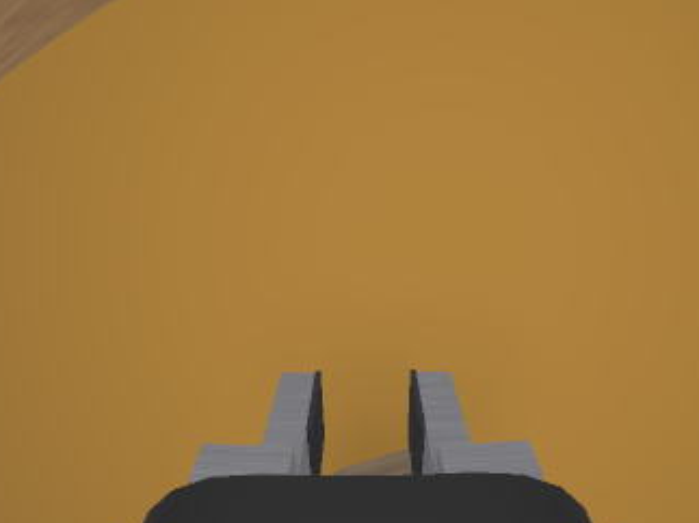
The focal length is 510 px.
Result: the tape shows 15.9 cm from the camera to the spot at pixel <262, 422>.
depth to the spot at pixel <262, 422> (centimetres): 15.9
